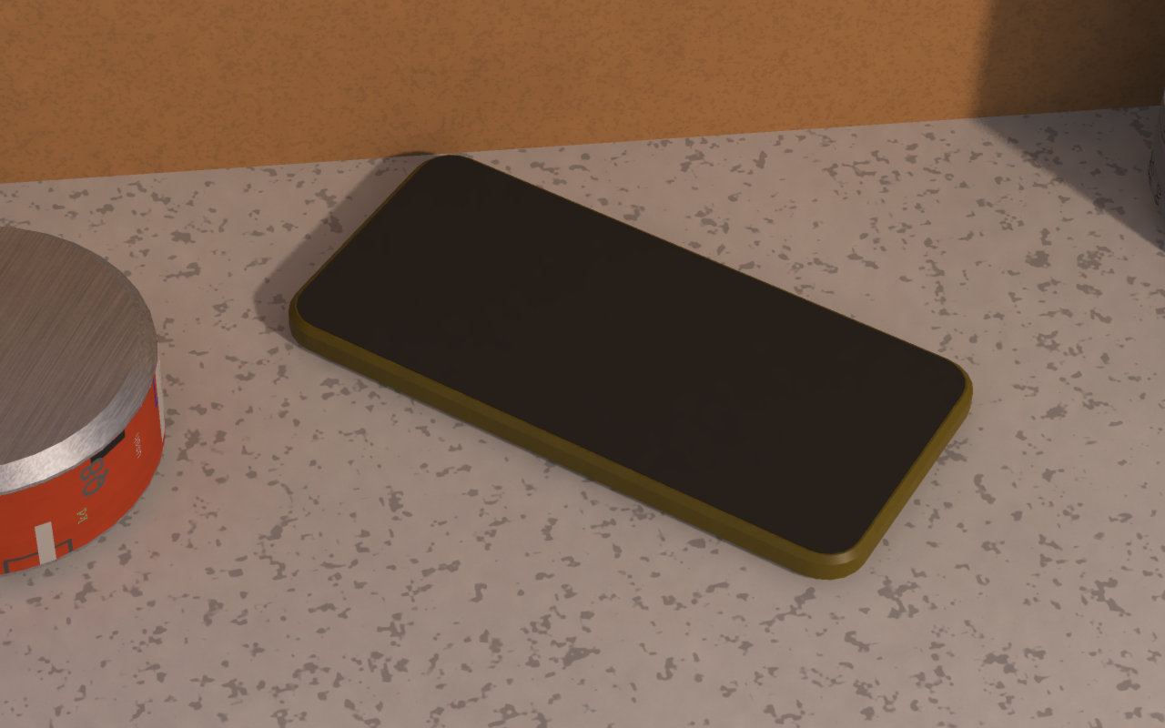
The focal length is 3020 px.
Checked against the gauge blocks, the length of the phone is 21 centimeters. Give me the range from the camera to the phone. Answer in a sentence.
Relative to the camera, the phone sits at a depth of 97 centimeters.

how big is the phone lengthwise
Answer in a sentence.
Along its longest axis, the phone measures 21 centimeters.

